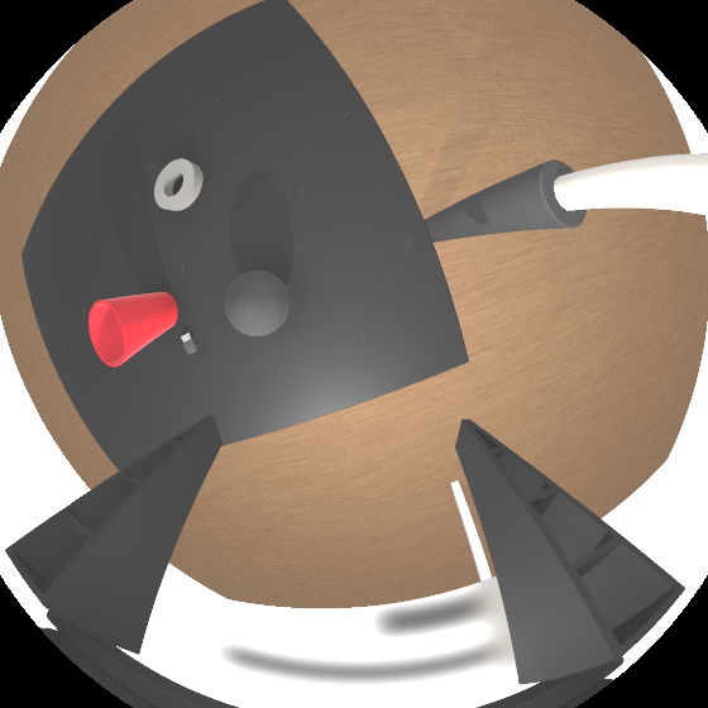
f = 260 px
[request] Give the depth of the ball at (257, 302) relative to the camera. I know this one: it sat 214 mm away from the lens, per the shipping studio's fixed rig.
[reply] 214 mm
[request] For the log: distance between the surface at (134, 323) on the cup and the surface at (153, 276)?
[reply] ~109 mm
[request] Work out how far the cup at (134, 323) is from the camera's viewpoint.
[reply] ~196 mm
